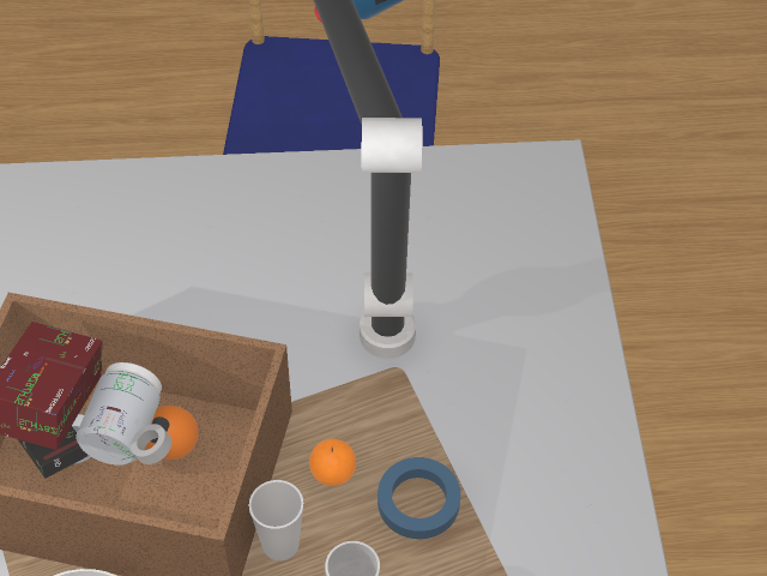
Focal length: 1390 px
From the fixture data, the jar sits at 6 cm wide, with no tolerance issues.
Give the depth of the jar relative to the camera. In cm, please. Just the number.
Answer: 135
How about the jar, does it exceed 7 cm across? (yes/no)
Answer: no
